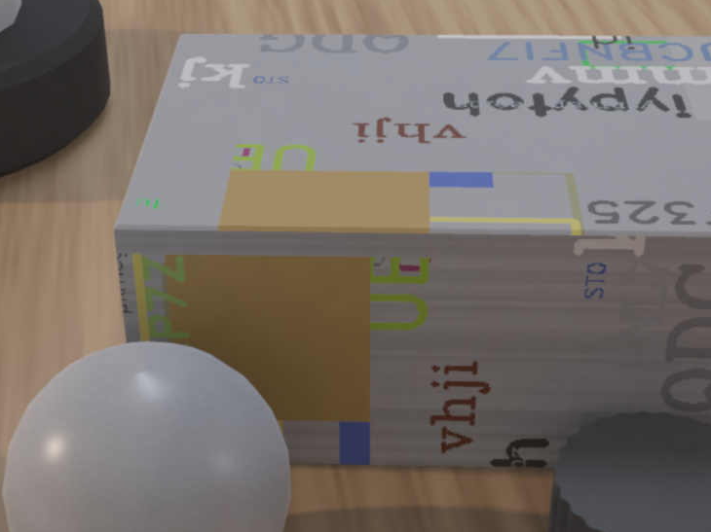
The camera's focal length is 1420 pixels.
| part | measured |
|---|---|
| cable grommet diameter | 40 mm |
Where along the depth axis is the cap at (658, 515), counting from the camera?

286 mm.

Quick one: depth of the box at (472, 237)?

296 mm.

